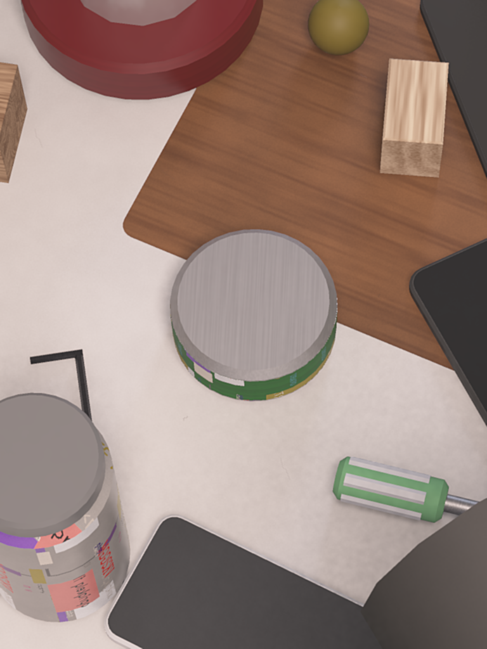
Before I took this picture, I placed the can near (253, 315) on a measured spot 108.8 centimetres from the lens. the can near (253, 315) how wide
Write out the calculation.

Depth = 108.8 cm, as given
Edge pixels: (170, 315), (337, 315)
Size in pixels = 337 - 170 = 167 px
Focal length: about 2150 px
Actual size = depth * size in pixels / focal length = 108.8 * 167 / 2150 = 8.5 cm
